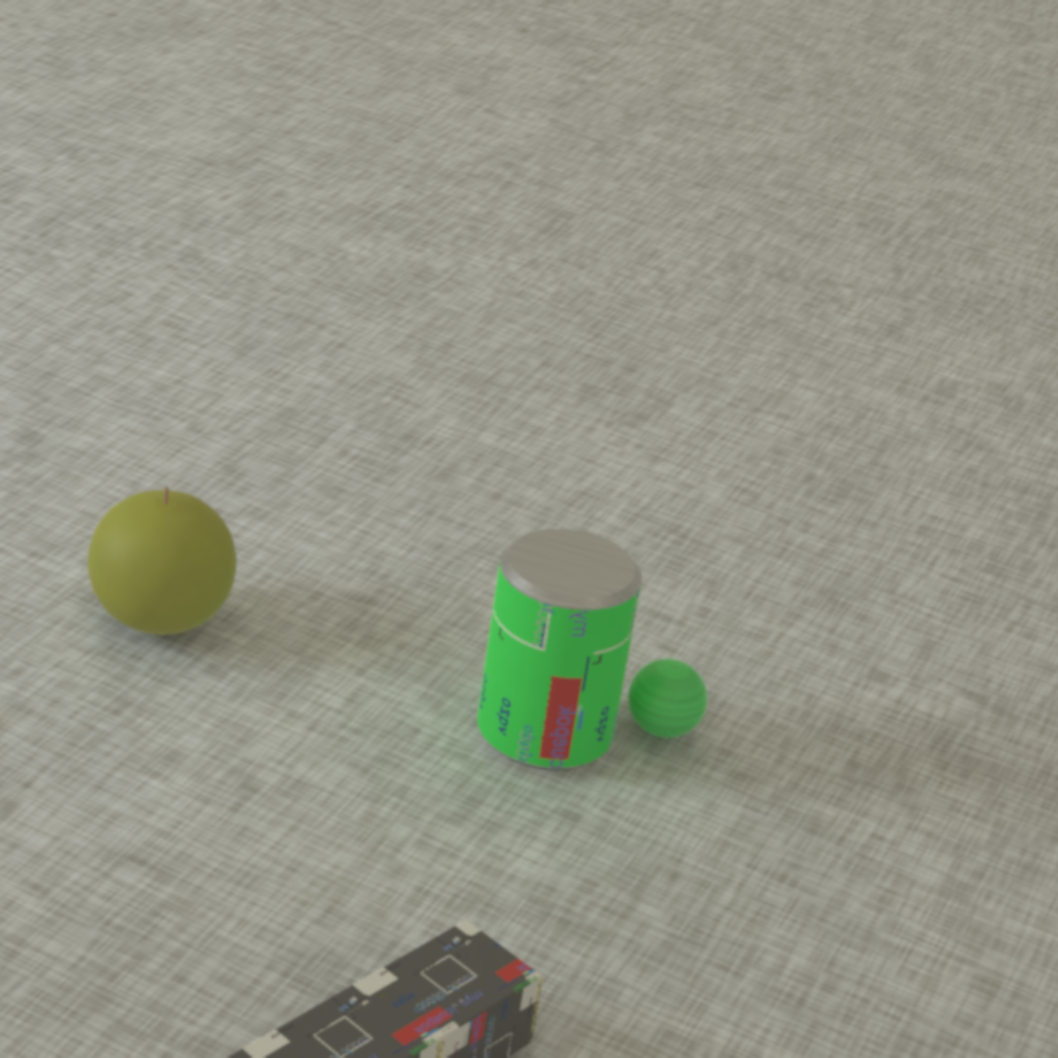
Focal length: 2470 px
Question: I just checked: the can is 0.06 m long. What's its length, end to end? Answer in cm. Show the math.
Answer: True span ~ 6.0 cm (your figure)
No estimate is needed, so the answer is 6.0 cm.
